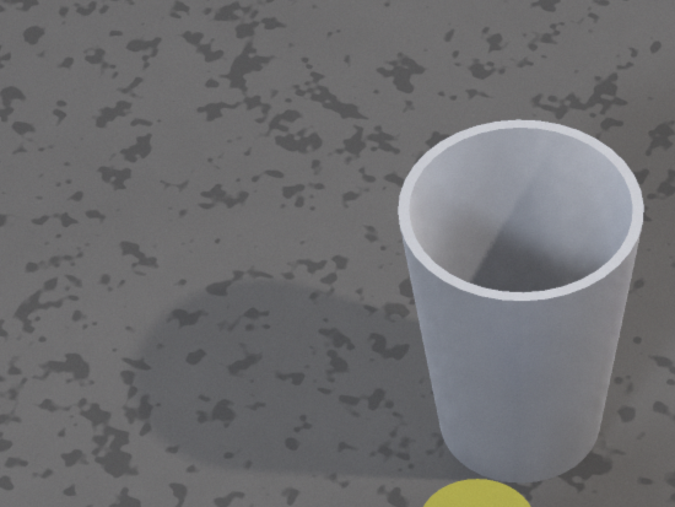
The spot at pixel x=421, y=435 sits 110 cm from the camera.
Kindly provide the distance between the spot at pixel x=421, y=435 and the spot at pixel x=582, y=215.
9 cm
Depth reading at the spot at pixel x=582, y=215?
106.5 cm
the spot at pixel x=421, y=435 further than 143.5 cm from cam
no
